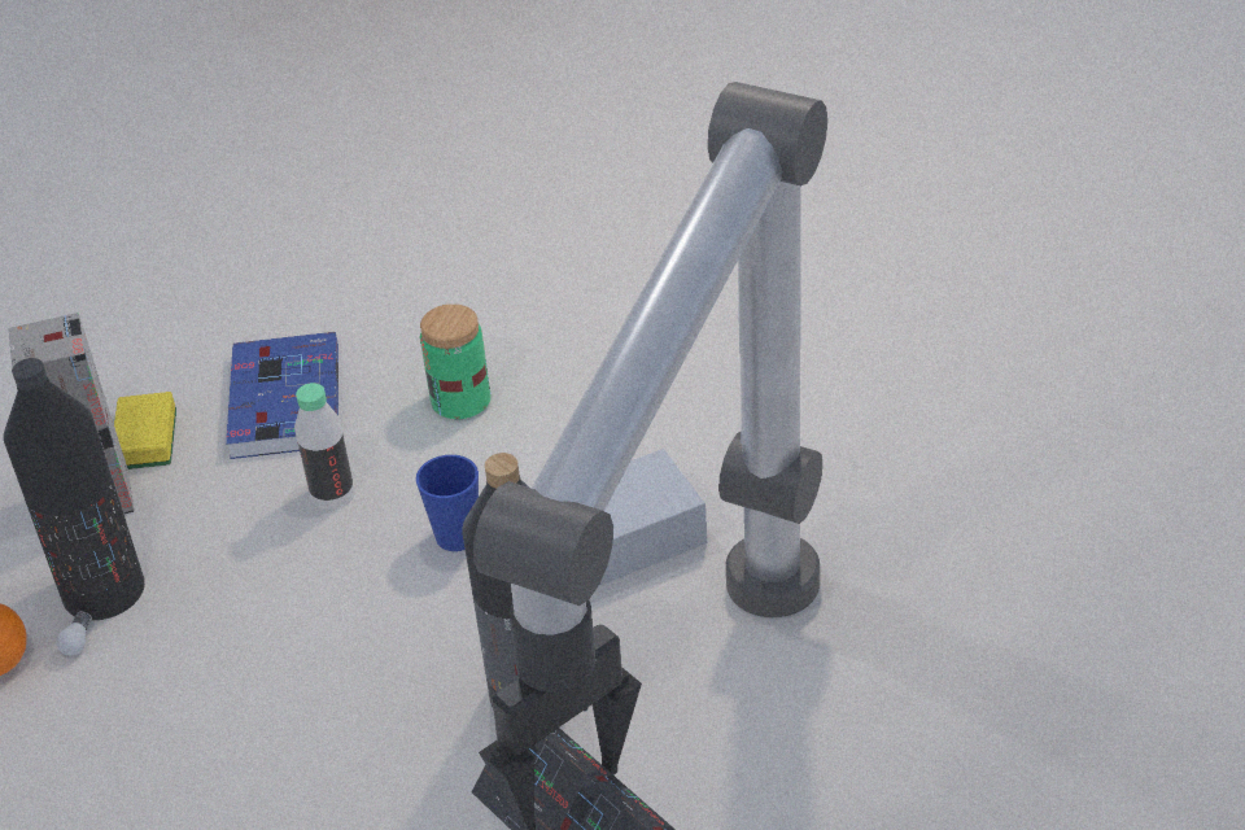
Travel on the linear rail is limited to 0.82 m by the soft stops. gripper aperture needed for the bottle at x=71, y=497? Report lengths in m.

0.09 m

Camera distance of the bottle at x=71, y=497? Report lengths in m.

1.99 m

